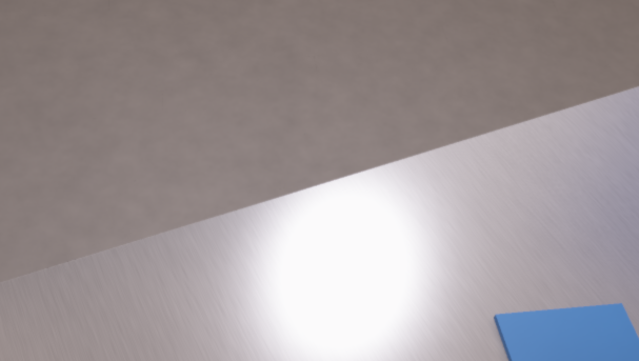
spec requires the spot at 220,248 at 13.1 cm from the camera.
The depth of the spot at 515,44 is 202.7 cm.
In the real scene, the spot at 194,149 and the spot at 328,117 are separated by 31.9 cm, point to point.
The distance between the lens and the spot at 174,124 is 168 cm.
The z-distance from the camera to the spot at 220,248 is 45.5 cm.
